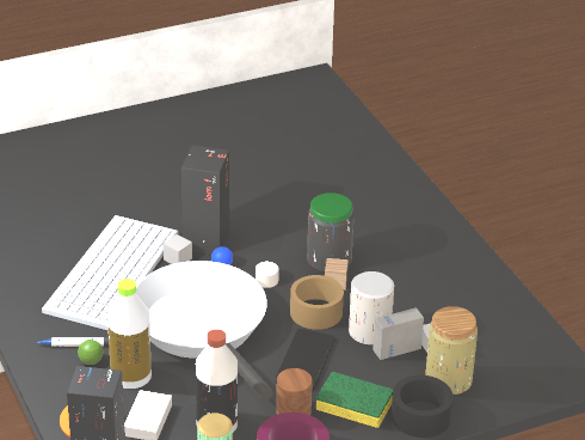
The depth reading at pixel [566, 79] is 491 cm.
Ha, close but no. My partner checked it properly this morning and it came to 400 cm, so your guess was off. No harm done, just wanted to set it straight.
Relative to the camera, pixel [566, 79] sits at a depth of 400 cm.
